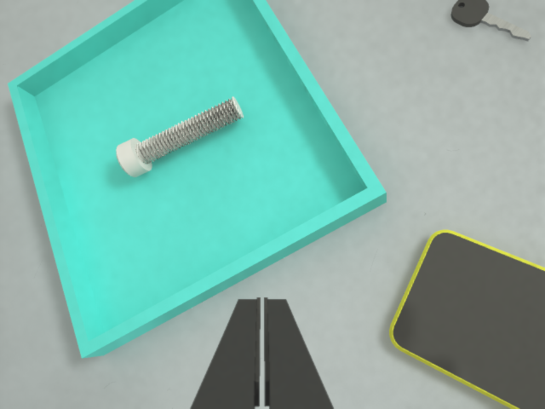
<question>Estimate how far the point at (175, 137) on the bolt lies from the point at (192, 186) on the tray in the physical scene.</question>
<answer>35 millimetres</answer>
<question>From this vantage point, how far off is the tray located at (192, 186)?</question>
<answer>286 millimetres</answer>
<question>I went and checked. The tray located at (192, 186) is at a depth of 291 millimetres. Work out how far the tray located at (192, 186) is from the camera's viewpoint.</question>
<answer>291 millimetres</answer>
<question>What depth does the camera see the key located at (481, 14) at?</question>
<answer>266 millimetres</answer>
